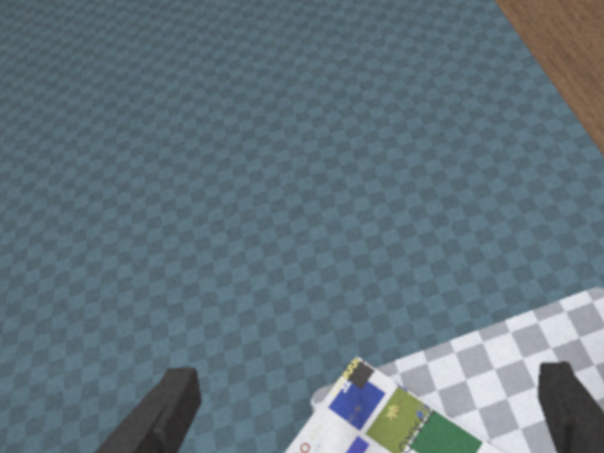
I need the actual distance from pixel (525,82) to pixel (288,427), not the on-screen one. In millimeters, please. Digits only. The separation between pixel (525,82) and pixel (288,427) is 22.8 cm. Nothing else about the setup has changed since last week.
228
